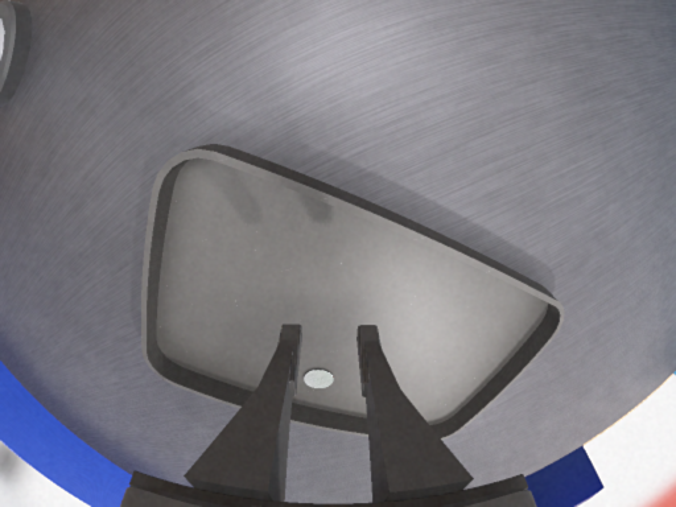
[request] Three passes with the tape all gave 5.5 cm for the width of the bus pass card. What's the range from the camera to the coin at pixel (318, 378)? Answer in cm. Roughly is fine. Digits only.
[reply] 22
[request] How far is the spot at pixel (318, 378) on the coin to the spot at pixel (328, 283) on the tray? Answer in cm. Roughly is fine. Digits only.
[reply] 9
